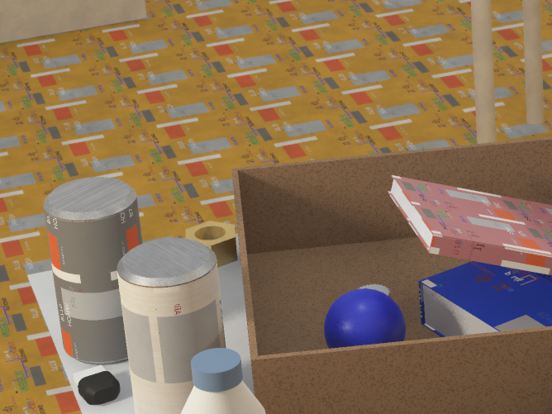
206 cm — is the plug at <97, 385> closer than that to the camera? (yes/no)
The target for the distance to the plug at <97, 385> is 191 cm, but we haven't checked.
Yes.
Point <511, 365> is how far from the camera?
142 cm.
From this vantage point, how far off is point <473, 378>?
142 cm.
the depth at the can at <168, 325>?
143 cm.
